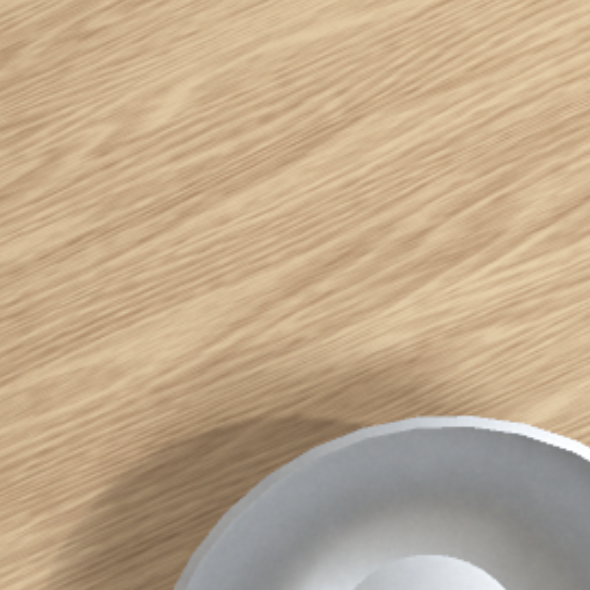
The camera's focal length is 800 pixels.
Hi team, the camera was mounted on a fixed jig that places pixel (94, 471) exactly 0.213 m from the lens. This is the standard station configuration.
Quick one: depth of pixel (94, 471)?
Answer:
0.213 m.
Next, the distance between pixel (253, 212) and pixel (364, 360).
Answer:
About 0.049 m.
